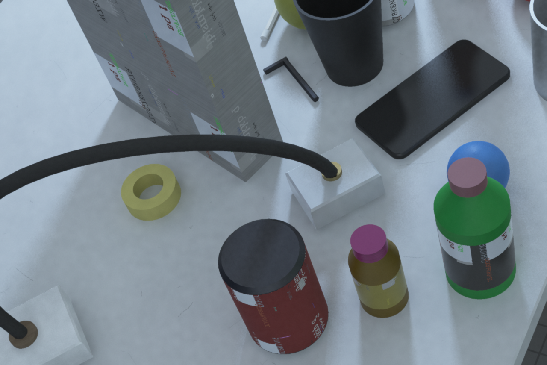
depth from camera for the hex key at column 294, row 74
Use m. 1.118
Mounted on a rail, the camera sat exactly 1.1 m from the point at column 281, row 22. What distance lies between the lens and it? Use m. 1.1
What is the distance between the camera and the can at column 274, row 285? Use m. 0.781
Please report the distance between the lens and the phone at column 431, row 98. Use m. 0.979
